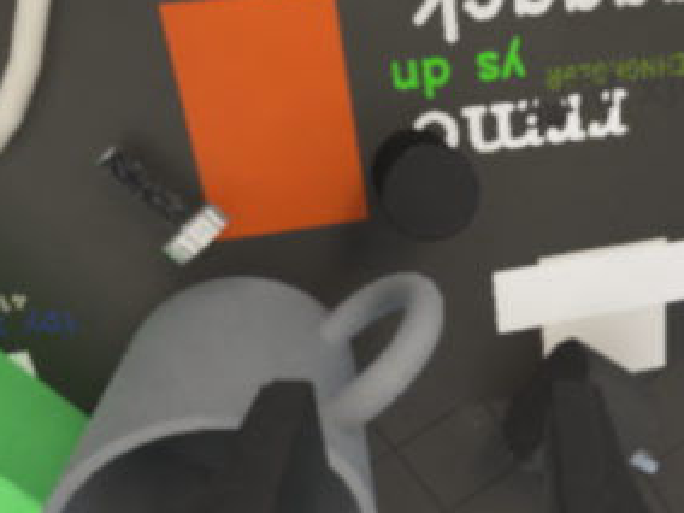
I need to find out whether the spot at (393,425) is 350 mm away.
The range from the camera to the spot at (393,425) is 253 mm.
